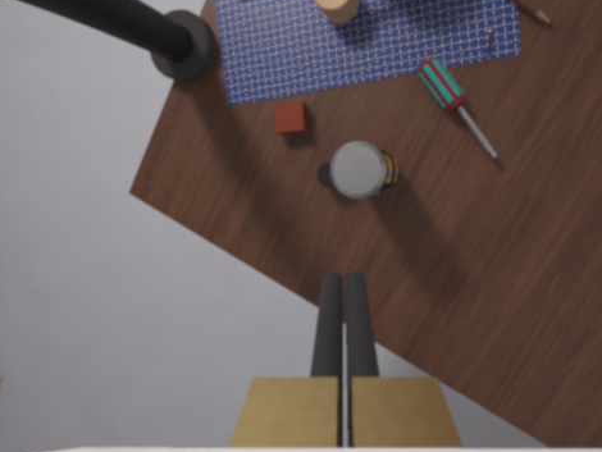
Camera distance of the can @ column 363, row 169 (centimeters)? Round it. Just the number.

36

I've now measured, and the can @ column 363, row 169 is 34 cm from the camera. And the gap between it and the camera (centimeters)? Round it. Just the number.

34

